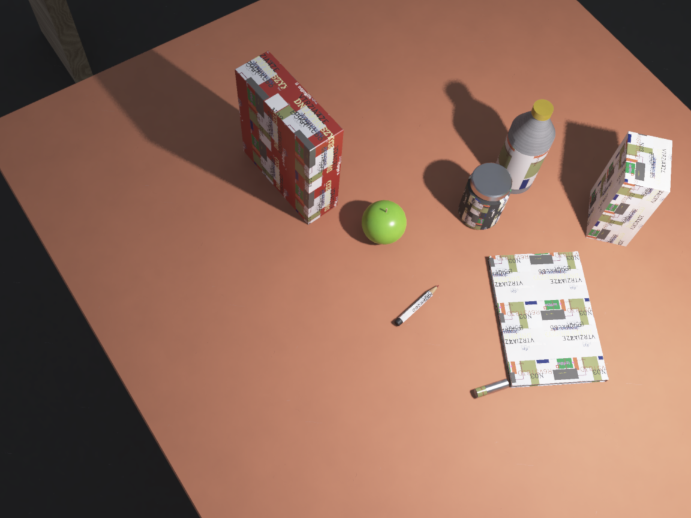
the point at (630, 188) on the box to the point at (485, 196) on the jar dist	20.6 cm
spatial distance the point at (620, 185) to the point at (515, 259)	19.6 cm
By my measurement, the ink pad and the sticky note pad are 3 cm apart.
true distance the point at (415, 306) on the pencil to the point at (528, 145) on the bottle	29.8 cm
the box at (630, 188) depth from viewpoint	113.8 cm
